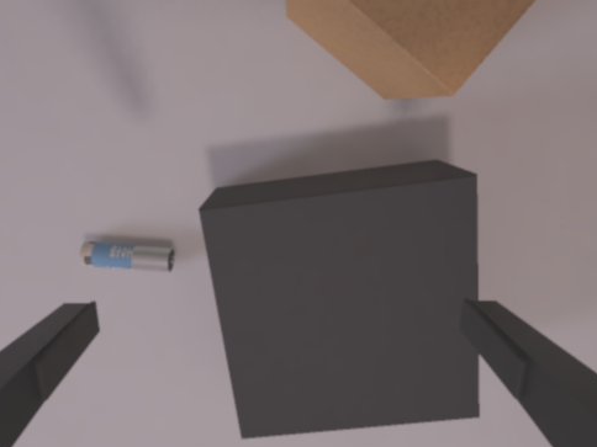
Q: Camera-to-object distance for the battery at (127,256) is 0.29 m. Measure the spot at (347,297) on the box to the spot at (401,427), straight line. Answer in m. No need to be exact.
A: 0.18 m
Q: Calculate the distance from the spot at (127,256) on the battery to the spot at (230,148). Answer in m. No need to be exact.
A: Straight line: 0.11 m.
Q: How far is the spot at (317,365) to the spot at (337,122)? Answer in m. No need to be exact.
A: Straight line: 0.16 m.
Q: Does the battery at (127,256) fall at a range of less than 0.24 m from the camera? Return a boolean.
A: false
